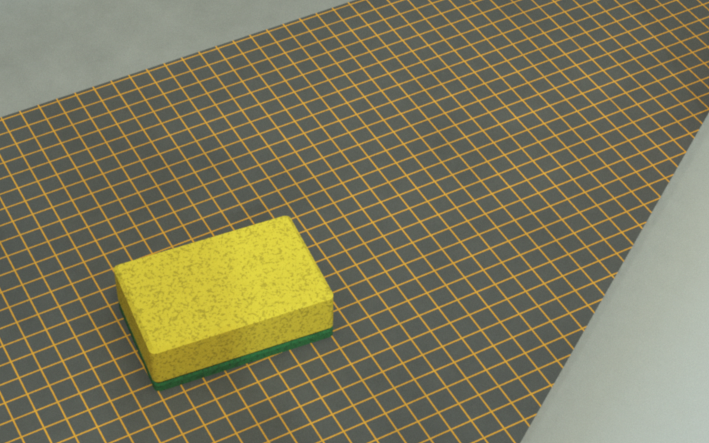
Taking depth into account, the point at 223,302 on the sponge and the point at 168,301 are 0.03 m apart.
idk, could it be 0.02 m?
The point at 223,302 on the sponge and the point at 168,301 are 0.03 m apart.
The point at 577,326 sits 0.76 m from the camera.
